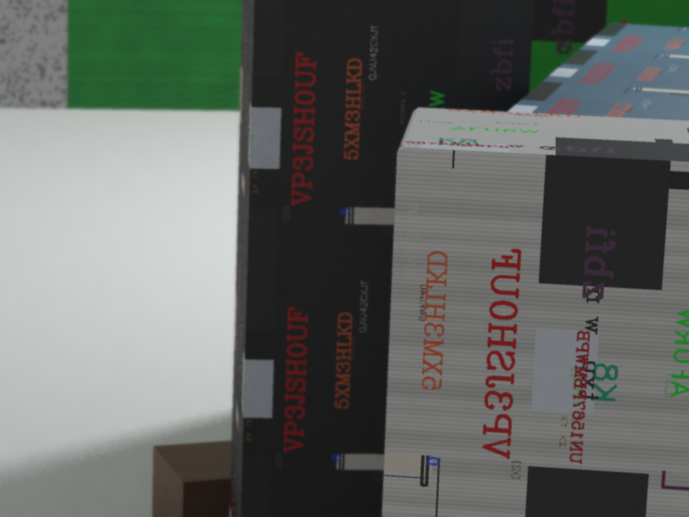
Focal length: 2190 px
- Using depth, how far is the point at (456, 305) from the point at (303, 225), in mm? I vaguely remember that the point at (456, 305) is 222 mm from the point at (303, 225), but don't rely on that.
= 204
